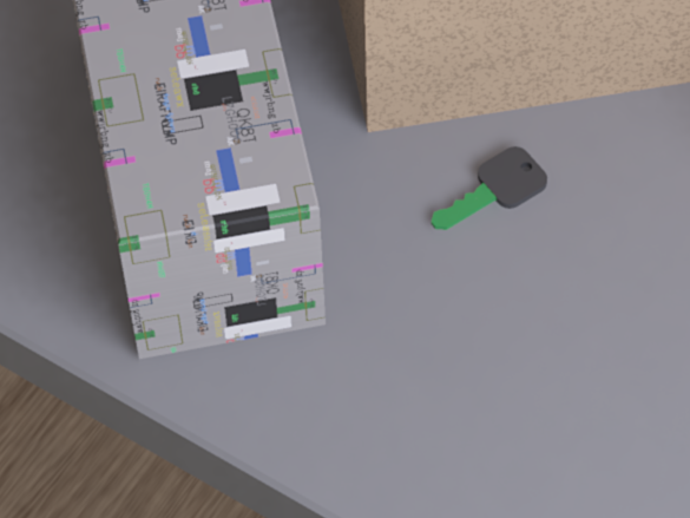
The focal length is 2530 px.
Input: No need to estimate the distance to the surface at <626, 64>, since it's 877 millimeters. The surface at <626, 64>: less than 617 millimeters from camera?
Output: No
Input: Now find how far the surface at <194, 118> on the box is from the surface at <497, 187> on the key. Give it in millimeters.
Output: 122 millimeters
